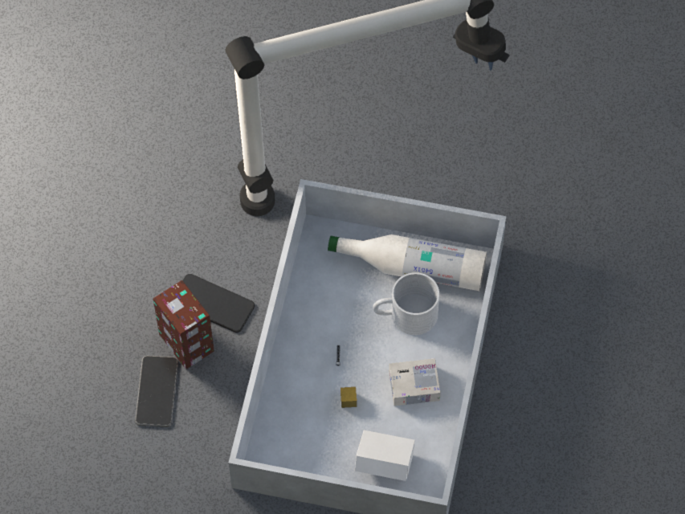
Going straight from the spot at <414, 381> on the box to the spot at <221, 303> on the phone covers 0.41 m.
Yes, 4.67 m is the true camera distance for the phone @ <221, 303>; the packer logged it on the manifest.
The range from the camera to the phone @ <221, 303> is 4.67 m.
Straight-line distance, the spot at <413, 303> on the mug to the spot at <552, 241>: 0.33 m.
